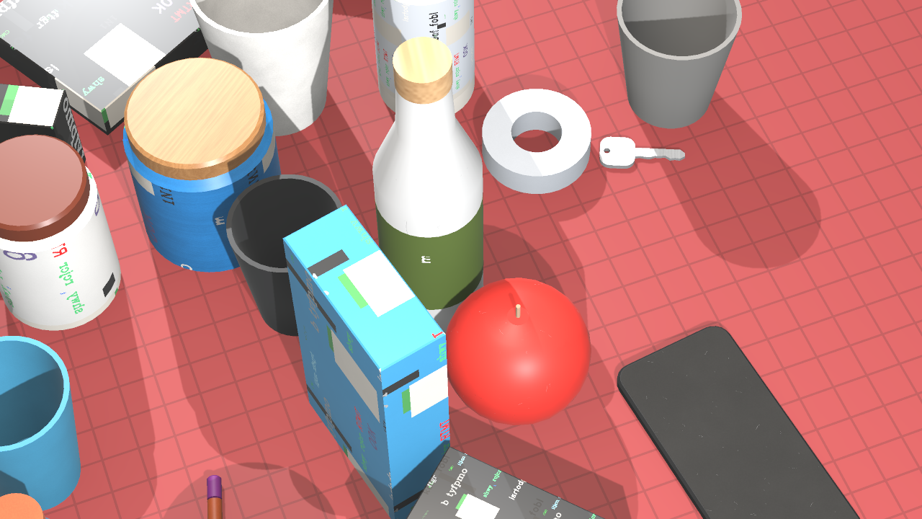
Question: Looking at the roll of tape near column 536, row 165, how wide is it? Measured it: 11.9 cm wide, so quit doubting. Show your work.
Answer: Physical span ≈ 11.9 cm (your figure)
No estimate is needed, so the answer is 11.9 cm.
